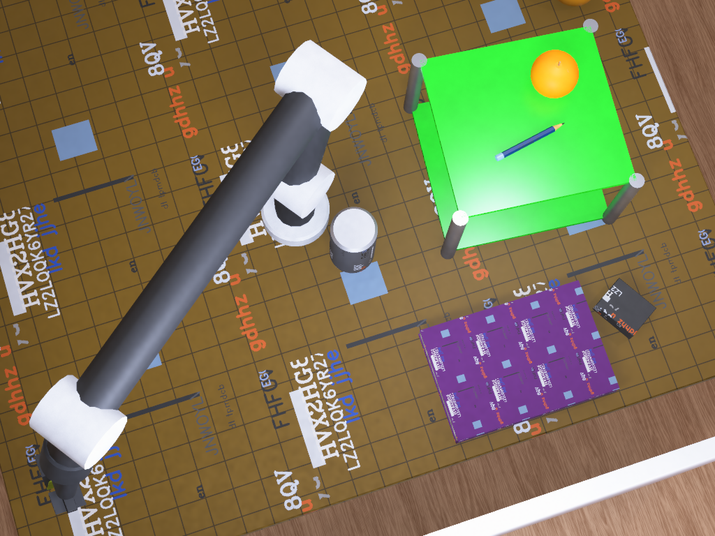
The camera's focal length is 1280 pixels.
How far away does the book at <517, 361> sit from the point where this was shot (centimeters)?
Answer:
183 centimetres
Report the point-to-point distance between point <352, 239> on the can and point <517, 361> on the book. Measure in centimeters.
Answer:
30 centimetres
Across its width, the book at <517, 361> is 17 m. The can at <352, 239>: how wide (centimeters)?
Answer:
6 centimetres
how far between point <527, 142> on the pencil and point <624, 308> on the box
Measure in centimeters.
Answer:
30 centimetres
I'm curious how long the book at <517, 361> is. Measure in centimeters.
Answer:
25 centimetres
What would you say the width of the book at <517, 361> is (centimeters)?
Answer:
Roughly 17 centimetres. The 17 m figure must have the wrong number or unit.
